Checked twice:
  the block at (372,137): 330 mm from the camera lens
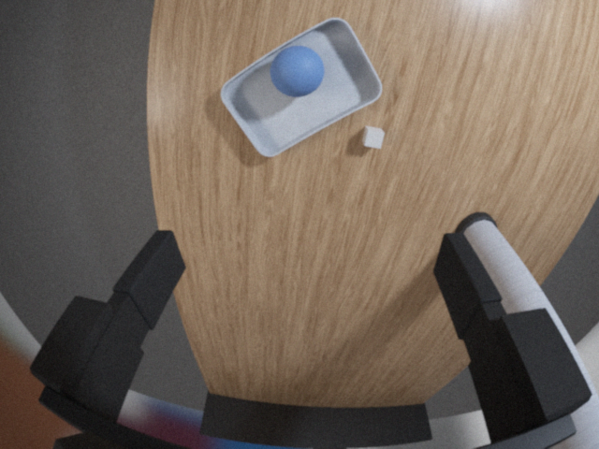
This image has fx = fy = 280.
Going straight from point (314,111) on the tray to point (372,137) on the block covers 82 mm.
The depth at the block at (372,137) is 330 mm.
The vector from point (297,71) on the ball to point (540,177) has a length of 441 mm.
